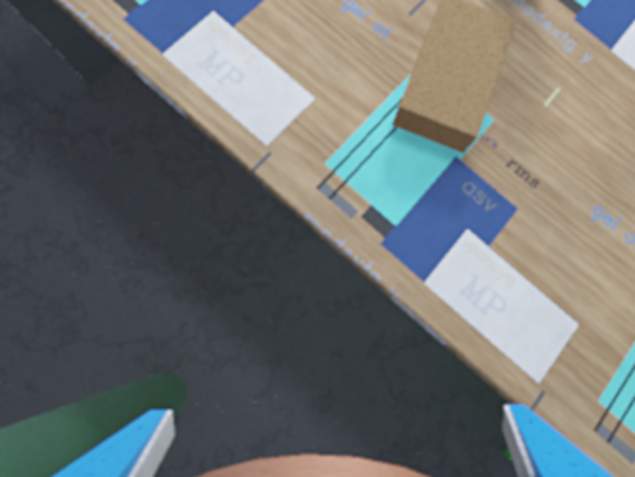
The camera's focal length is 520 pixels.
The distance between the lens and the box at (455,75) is 40.4 cm.
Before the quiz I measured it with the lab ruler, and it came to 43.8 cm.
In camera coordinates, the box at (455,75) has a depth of 43.8 cm.
